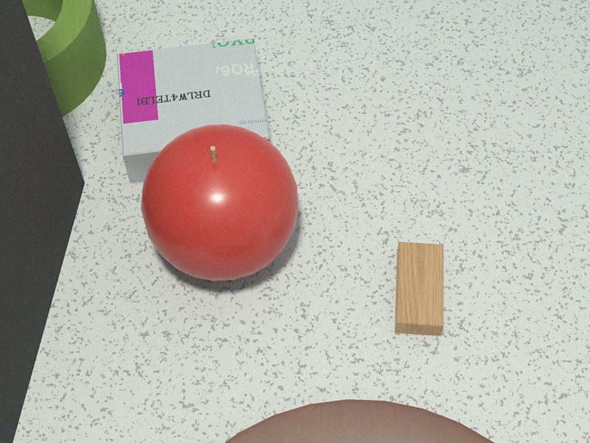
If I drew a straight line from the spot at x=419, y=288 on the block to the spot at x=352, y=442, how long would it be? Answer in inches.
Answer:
3.5
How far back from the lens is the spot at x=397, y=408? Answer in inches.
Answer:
18.4
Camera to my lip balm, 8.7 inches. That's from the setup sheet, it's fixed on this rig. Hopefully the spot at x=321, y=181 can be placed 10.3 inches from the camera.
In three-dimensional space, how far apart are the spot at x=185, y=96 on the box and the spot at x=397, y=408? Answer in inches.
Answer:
8.3
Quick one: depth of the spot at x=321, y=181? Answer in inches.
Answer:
21.8
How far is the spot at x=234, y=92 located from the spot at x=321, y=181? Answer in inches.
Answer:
2.8
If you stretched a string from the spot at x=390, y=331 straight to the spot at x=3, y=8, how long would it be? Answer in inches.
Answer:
9.6
